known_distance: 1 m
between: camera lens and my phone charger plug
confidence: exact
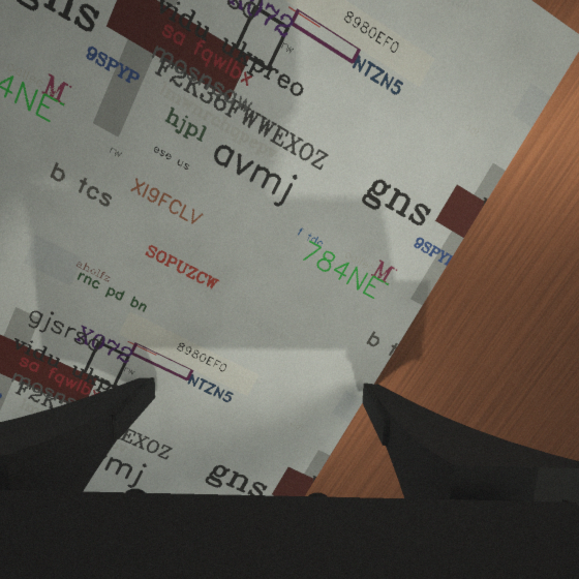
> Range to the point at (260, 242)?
0.117 m
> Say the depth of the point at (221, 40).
0.105 m
